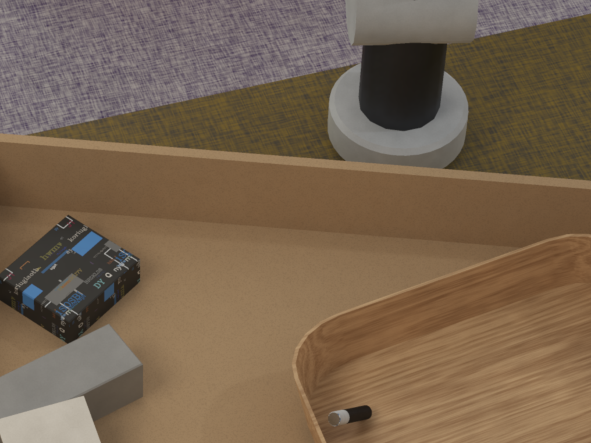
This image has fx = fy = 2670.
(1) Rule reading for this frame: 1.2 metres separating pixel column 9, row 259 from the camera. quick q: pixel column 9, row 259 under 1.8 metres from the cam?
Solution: Yes
